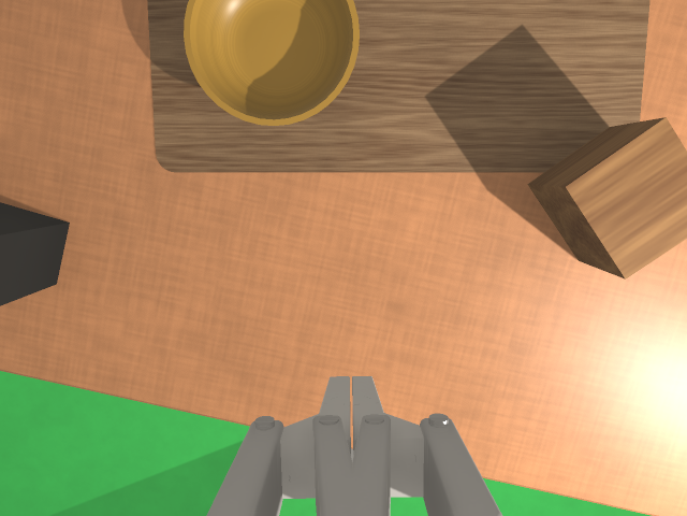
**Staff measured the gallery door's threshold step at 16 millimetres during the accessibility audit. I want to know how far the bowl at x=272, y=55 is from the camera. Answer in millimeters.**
278 millimetres

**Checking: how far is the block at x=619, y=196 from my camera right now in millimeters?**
240 millimetres

